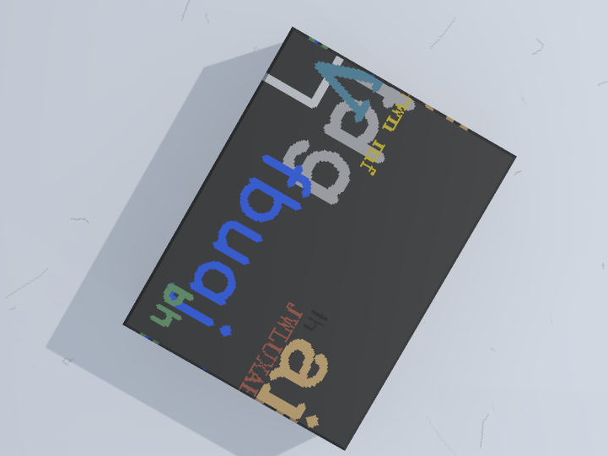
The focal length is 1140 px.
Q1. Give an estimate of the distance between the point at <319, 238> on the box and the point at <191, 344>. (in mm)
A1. about 40 millimeters

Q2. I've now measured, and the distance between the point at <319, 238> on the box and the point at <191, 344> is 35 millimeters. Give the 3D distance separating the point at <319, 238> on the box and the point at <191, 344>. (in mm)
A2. 35 millimeters

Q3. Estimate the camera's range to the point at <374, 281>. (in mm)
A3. about 239 millimeters

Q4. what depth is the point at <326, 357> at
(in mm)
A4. about 240 millimeters

